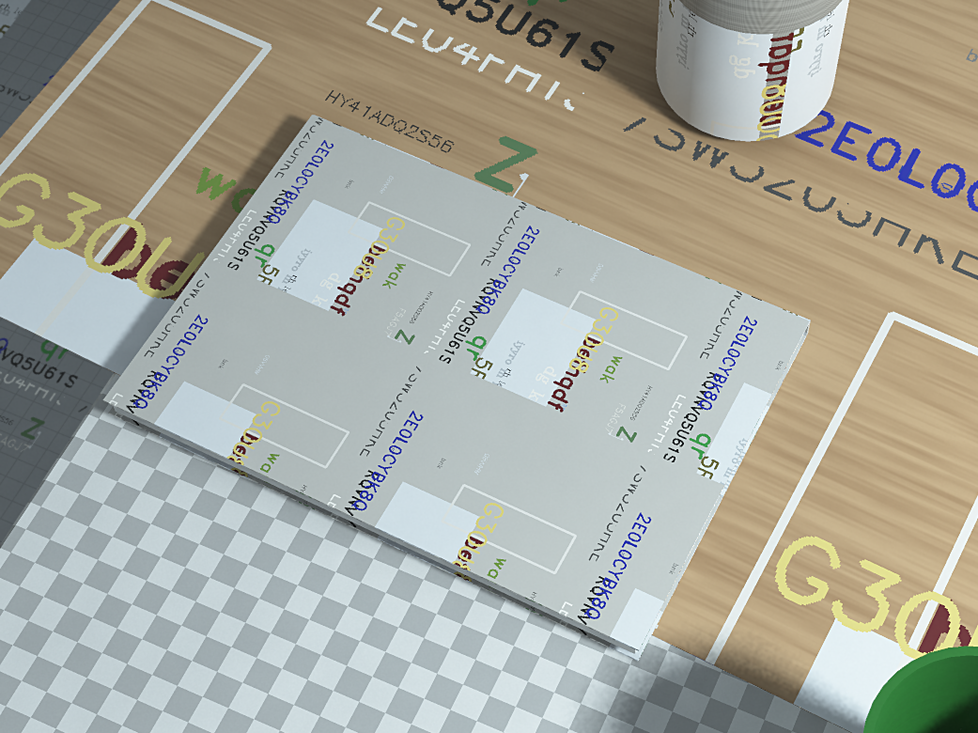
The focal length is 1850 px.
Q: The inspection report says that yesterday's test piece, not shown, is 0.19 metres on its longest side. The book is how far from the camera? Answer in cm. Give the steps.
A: True size ≈ 21.7 cm
Edge pixels: (212, 251), (725, 491)
Size in the image = sqrt((725 - 212)^2 + (491 - 251)^2) = 566 px
Depth = focal length * true size / size in the image = 1850 * 21.7 / 566 = 70.9 cm
